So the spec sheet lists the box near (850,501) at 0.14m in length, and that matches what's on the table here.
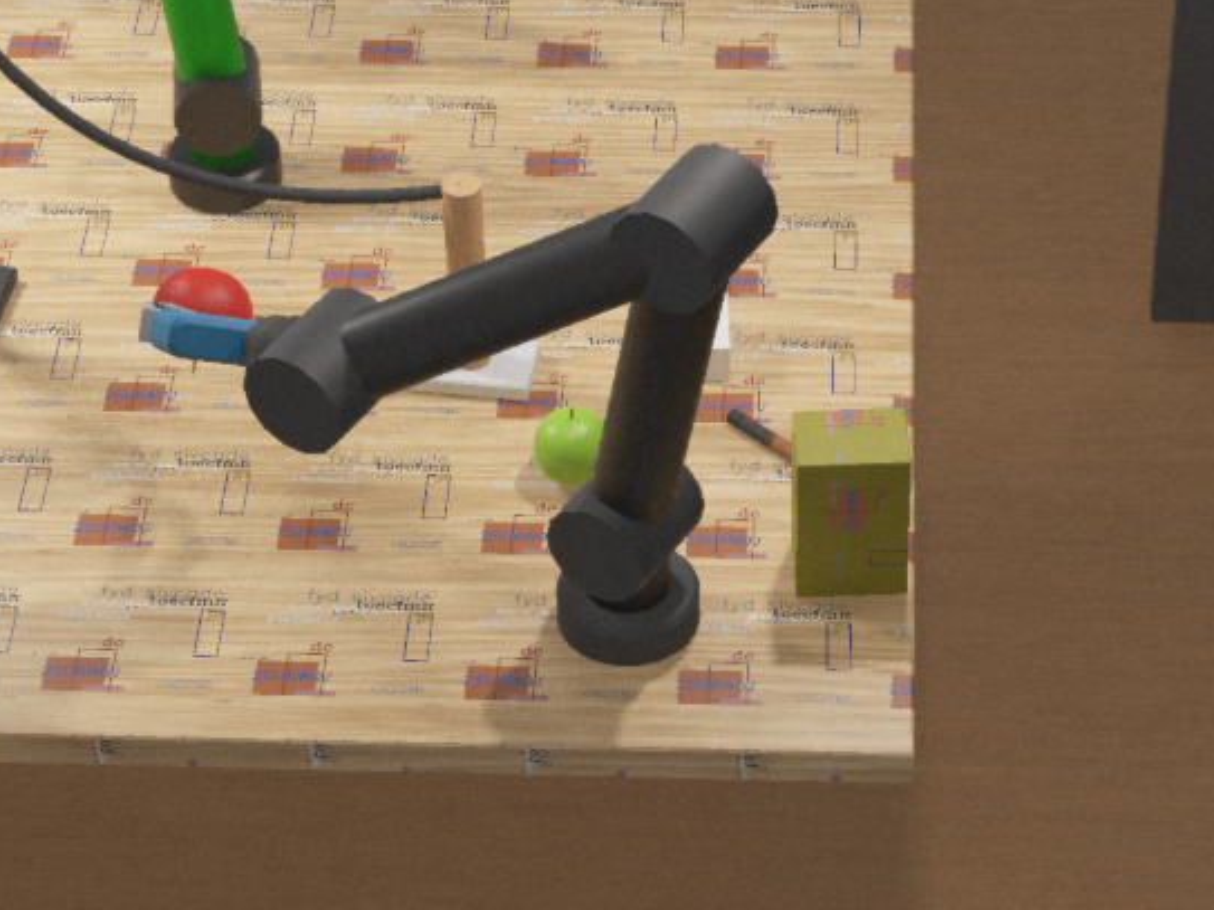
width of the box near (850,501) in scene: 0.08m.
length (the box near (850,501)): 0.14m.
